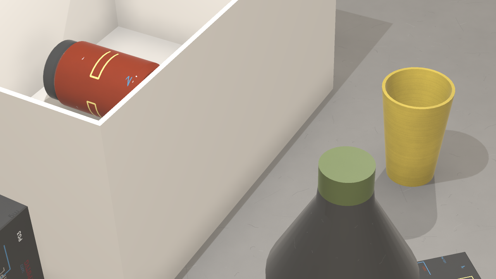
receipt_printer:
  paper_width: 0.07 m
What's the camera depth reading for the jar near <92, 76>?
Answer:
roughly 1.004 m
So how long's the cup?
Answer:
roughly 0.118 m
